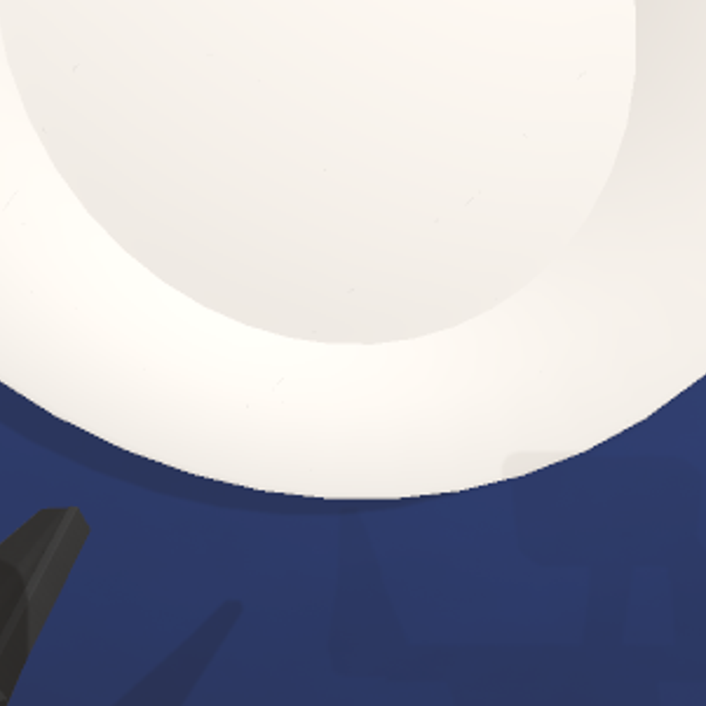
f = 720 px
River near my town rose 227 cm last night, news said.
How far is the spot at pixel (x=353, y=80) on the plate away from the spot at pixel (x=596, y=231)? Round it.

7 cm

